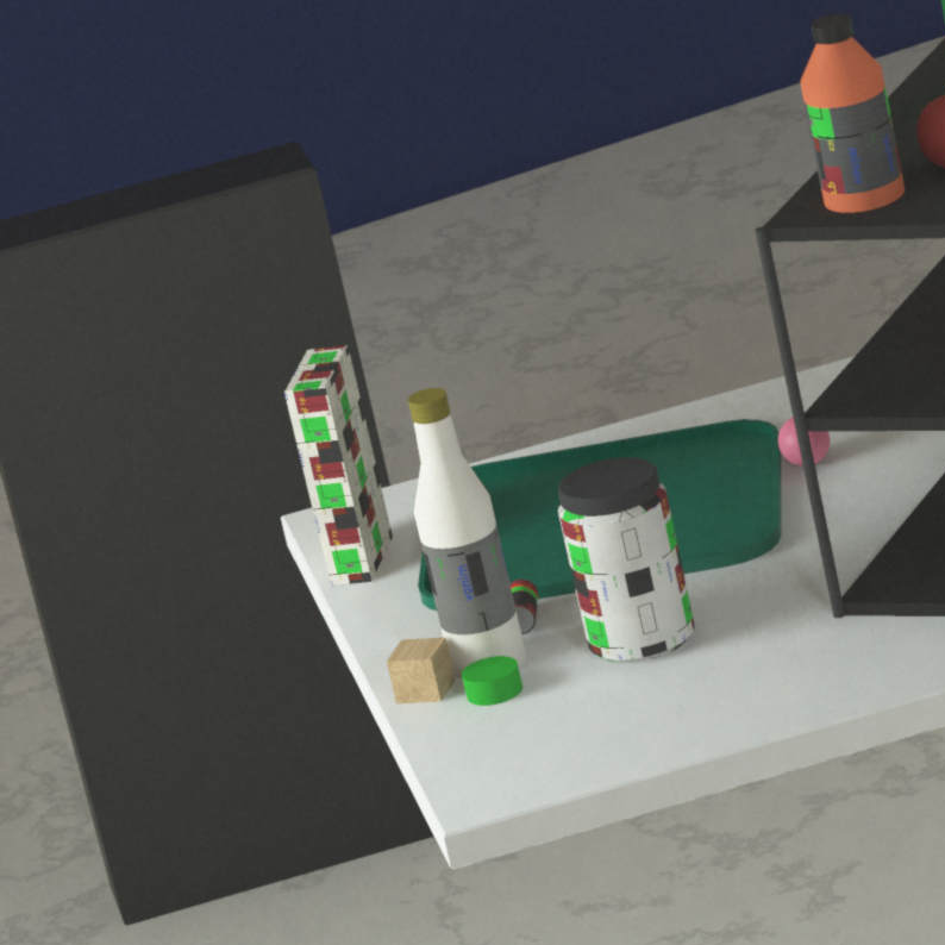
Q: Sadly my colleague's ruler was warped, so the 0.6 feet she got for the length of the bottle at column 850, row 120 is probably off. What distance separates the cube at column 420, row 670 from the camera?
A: 14.4 feet.
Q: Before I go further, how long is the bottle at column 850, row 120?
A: 0.5 feet.
